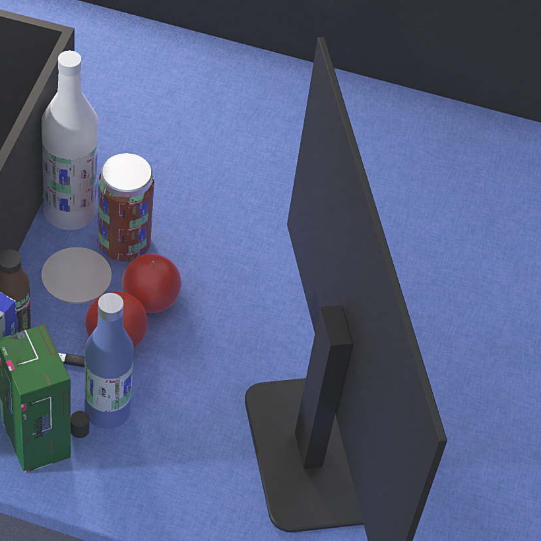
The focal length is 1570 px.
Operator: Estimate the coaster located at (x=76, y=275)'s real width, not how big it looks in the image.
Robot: approx. 0.1 m
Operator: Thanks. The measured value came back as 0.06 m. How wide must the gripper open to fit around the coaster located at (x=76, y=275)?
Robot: 0.06 m
